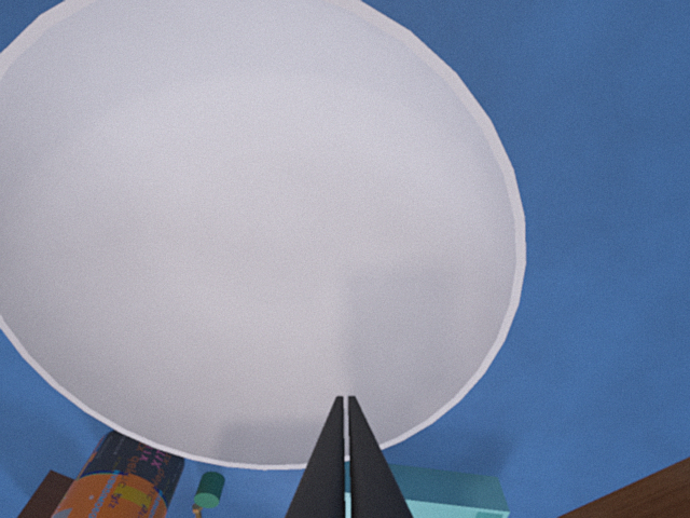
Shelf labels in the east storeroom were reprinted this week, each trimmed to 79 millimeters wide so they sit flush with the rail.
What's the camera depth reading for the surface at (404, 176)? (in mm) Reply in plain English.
Seen from the camera, the surface at (404, 176) lies at a depth of 161 millimeters.

